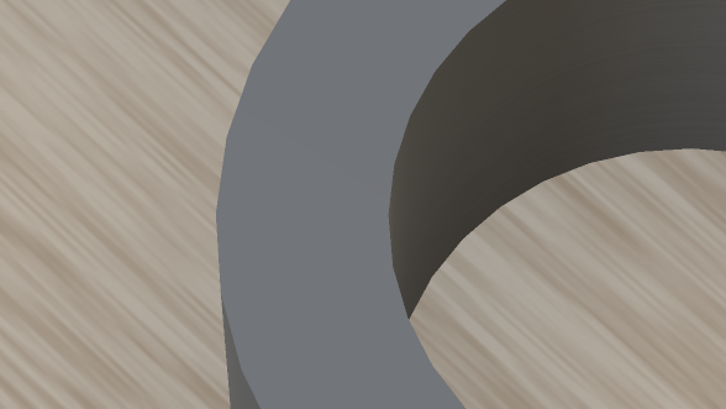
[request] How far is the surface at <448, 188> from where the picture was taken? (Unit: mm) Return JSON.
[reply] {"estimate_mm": 472}
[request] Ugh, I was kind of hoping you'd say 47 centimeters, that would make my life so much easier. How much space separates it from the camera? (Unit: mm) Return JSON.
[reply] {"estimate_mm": 472}
